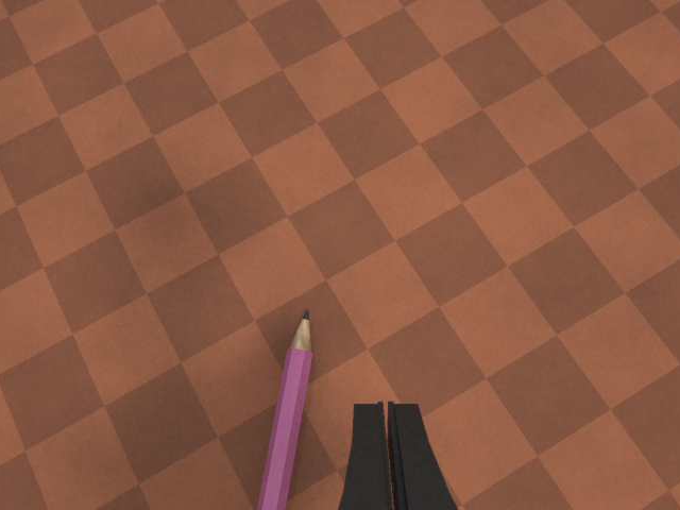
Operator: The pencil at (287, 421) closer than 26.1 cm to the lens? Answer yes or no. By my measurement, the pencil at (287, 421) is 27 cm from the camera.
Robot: No.
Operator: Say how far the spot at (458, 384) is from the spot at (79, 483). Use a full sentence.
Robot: From the spot at (458, 384) to the spot at (79, 483) it is 16.5 cm.
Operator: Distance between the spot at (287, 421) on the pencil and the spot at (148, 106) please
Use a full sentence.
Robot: The 3D distance between the spot at (287, 421) on the pencil and the spot at (148, 106) comes to 17.7 cm.
